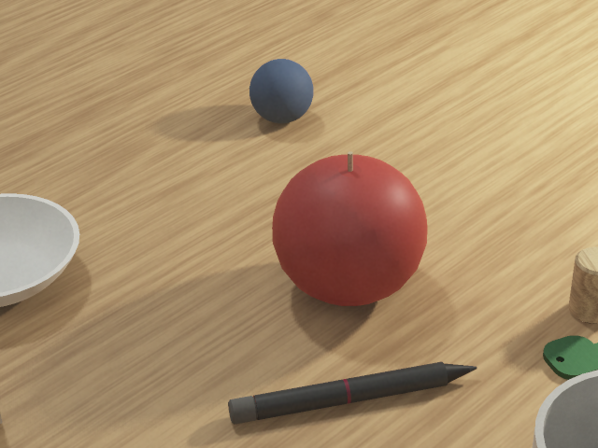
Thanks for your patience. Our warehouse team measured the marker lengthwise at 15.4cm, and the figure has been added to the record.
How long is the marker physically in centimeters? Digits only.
15.4
